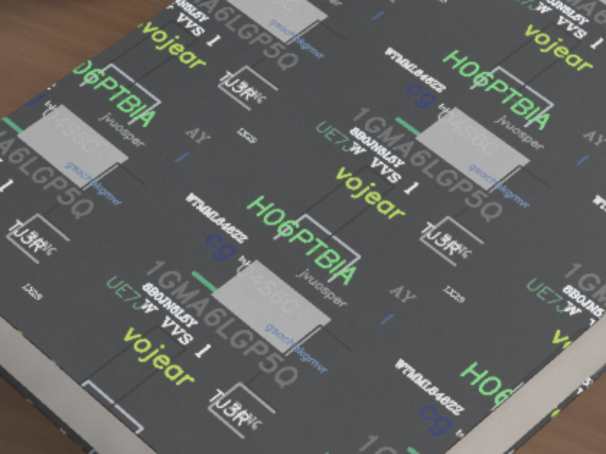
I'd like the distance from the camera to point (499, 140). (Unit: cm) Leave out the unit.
62.4
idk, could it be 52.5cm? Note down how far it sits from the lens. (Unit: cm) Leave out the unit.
62.4
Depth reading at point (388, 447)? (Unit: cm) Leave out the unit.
56
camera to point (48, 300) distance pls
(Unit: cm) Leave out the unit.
58.8
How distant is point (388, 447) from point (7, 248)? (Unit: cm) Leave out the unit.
11.6
